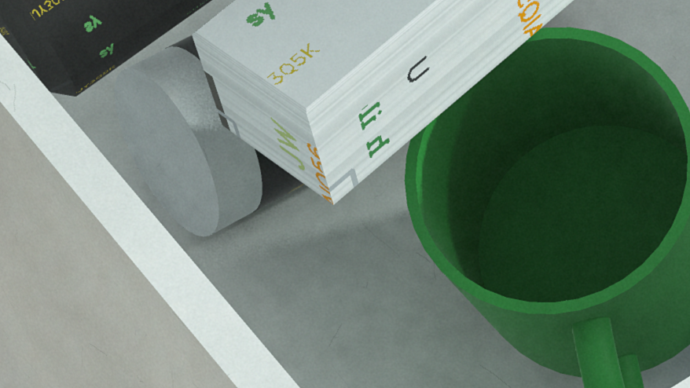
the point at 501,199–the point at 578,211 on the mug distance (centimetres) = 2.3
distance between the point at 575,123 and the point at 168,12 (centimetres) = 14.1
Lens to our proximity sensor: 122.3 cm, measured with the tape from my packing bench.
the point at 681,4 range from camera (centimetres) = 82.4
